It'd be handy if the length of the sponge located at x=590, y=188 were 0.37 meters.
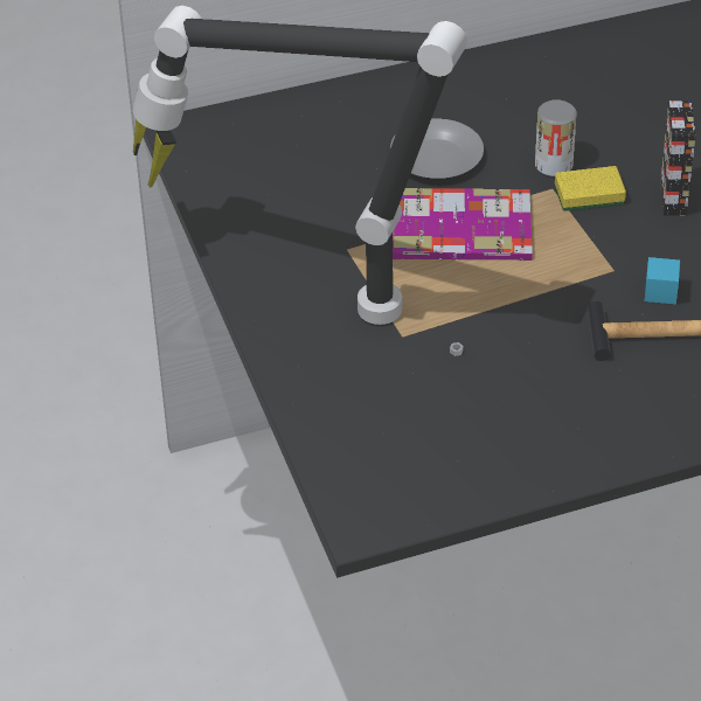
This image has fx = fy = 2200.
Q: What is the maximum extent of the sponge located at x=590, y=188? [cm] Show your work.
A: Distance ≈ 372.5 cm
Endpoints: (557, 192), (623, 184)
Apparent size = √((623 - 557)² + (192 - 184)²) = 66 px
True size = distance · apparent size / focal length = 372.5 · 66 / 2200 = 11.2 cm
